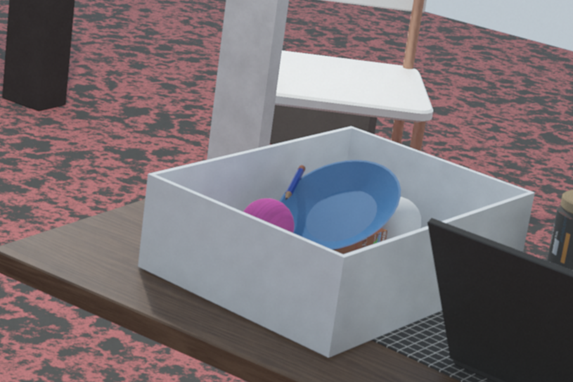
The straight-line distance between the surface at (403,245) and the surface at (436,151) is 3.14 m.
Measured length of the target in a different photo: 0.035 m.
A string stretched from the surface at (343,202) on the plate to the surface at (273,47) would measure 1.46 m.
